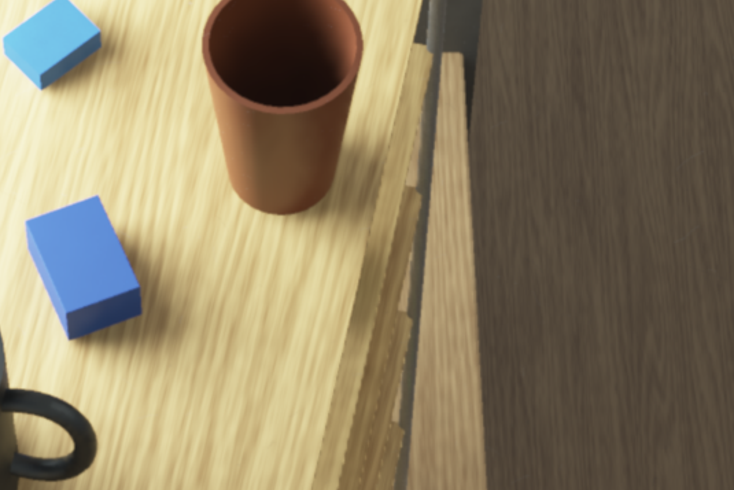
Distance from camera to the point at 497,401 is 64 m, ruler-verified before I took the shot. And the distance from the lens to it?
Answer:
About 3.42 m, going by the photo. Is 64 m a typo?
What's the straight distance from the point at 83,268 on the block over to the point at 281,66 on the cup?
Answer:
about 0.12 m
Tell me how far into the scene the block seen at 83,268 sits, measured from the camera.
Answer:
about 1.57 m
